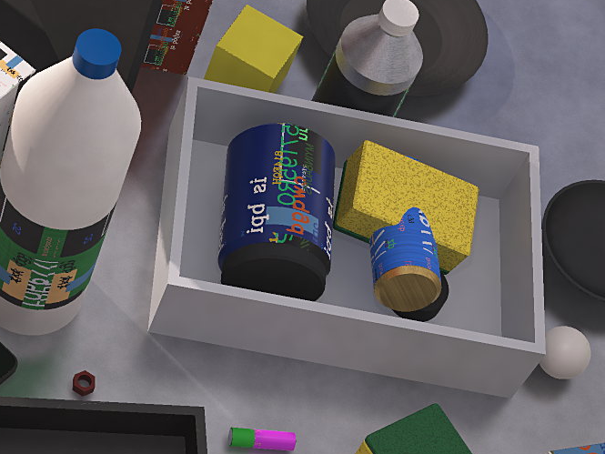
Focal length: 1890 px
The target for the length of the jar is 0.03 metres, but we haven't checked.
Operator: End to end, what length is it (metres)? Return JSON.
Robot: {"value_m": 0.14}
